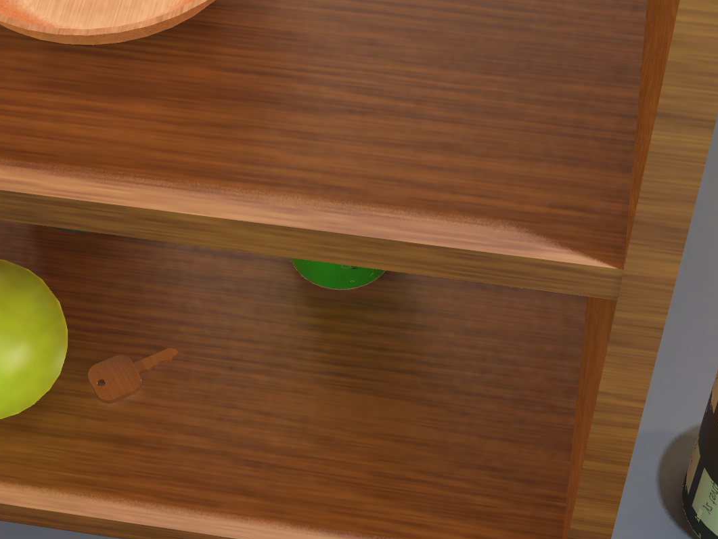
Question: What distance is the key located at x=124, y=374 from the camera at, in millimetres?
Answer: 810 millimetres

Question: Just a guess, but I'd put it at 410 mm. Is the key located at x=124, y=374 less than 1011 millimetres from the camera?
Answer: yes

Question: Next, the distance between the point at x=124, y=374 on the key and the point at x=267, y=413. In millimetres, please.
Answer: 72 millimetres

